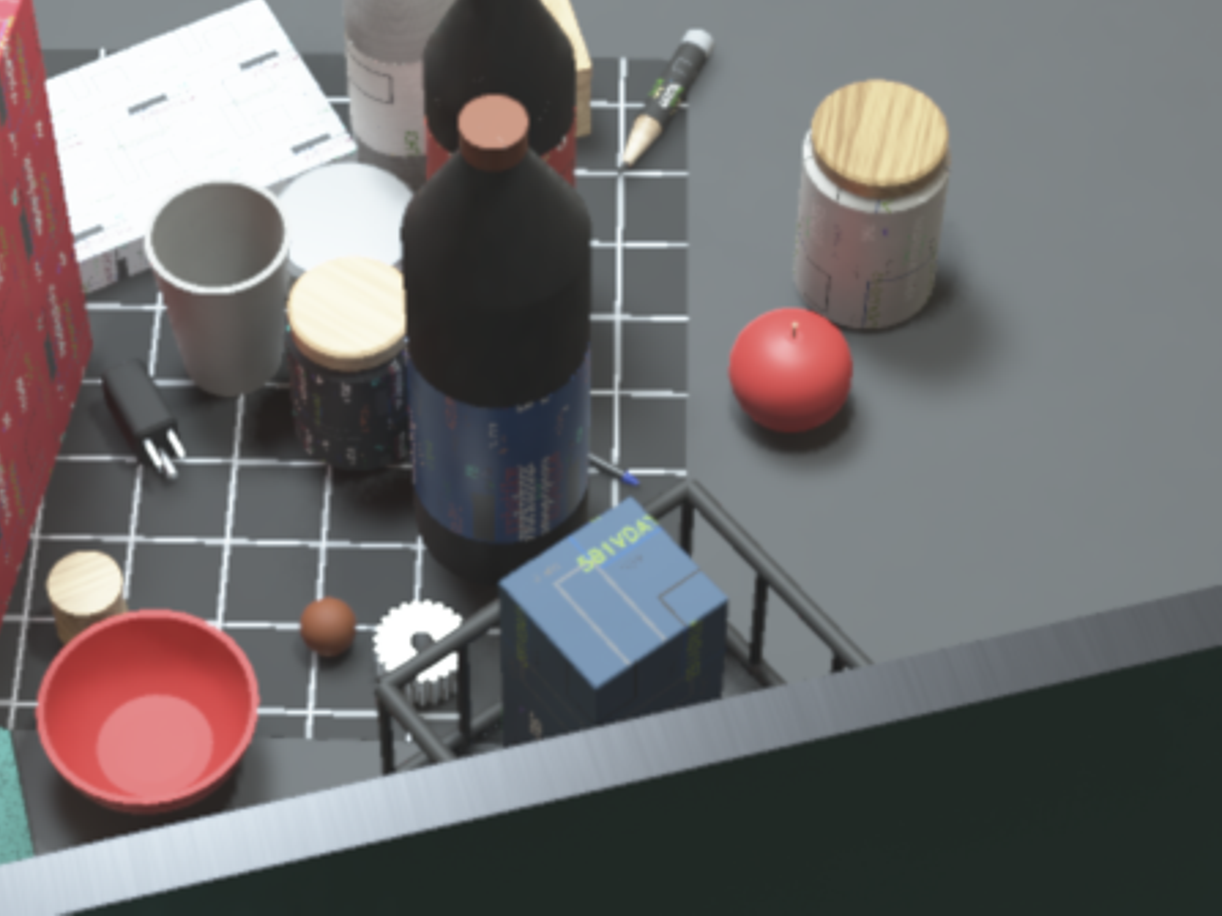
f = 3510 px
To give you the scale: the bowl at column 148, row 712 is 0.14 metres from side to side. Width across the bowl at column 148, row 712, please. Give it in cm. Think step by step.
True size ≈ 14.0 cm (as stated)
Answer: 14.0 cm
